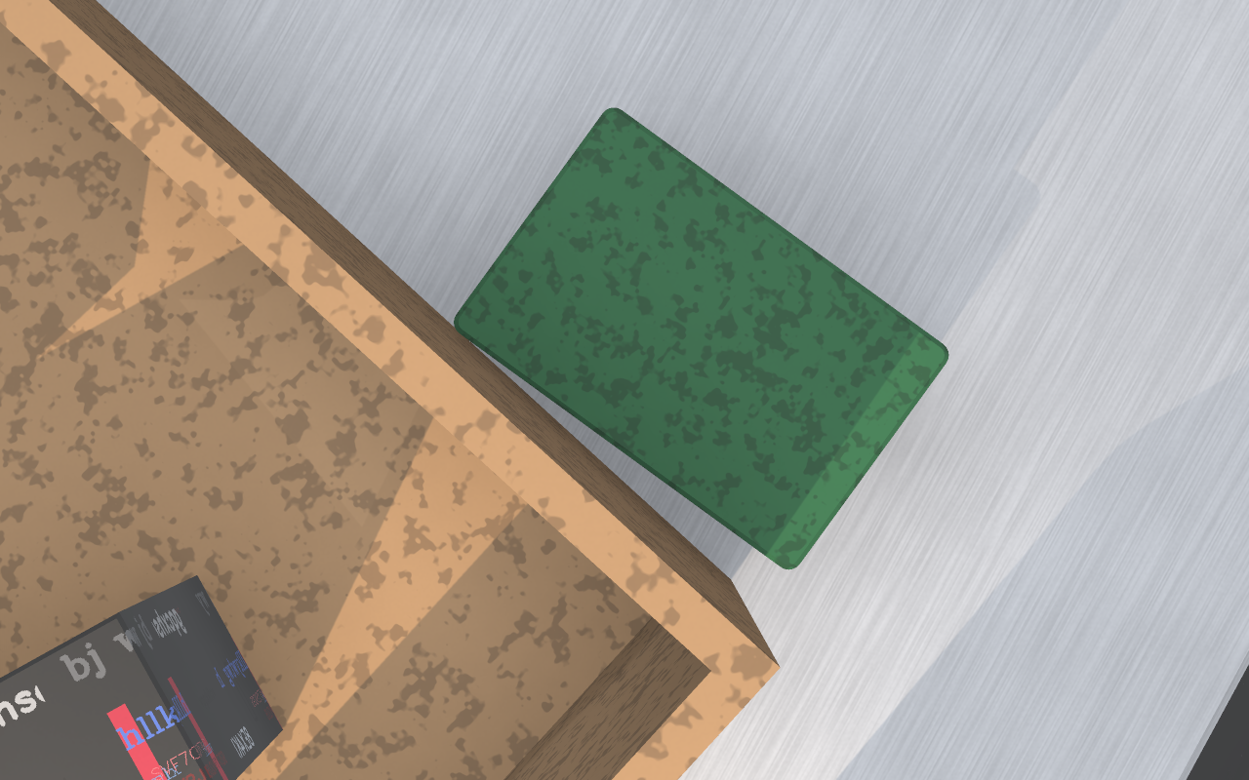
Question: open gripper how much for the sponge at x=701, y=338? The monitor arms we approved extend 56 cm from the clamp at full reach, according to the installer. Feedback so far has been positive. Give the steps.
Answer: Distance from the camera ≈ 52.5 cm
Opposite edges: (619, 450), (782, 227)
Size in the image = √((782 − 619)² + (450 − 227)²) = 276 px
Focal length ≈ 2620 px
True size = distance from the camera × size in the image / focal length = 52.5 × 276 / 2620 = 5.5 cm
